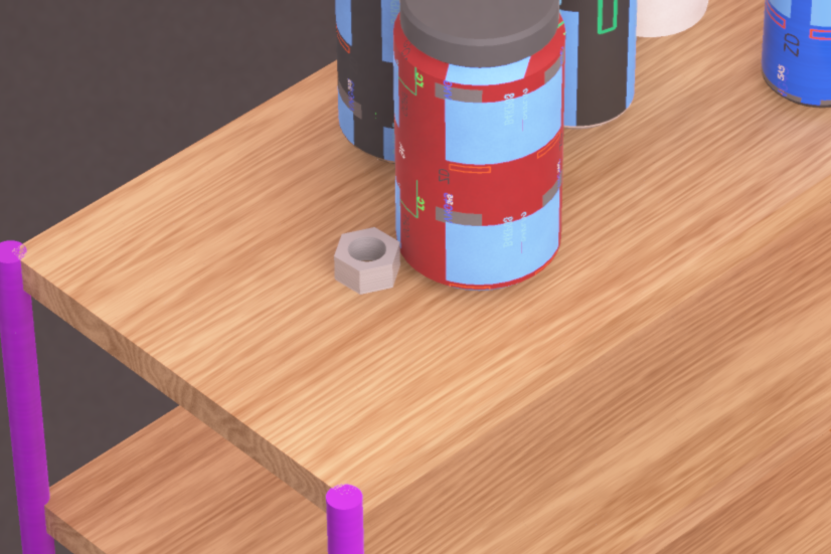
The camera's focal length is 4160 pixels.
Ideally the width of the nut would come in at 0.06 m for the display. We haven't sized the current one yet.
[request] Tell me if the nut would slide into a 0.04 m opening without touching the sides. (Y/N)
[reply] Y.
